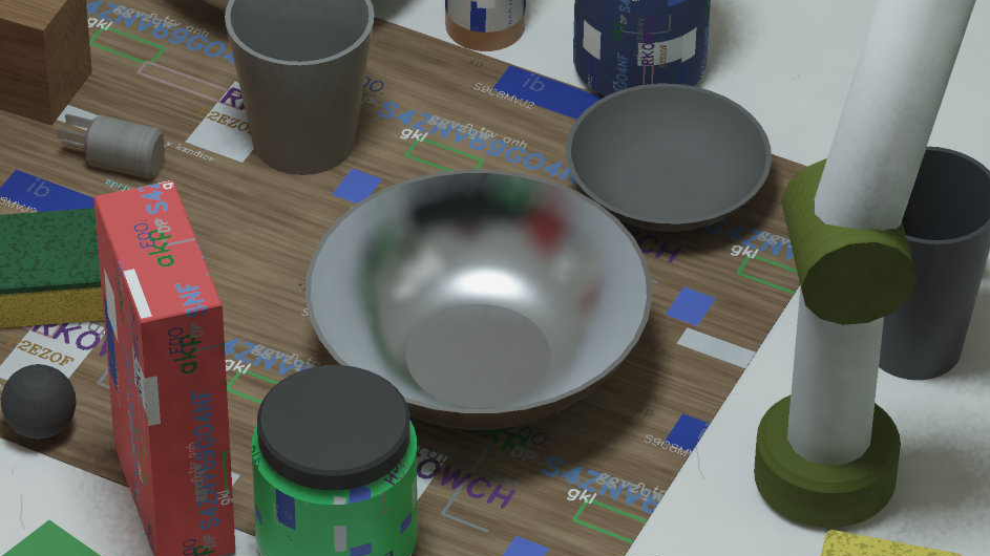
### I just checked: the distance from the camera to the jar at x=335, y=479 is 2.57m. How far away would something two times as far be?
It works out to 5.14m.

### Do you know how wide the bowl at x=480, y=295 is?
0.23m

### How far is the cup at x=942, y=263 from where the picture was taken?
2.7m from the camera.

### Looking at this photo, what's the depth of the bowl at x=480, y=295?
2.83m from the camera.

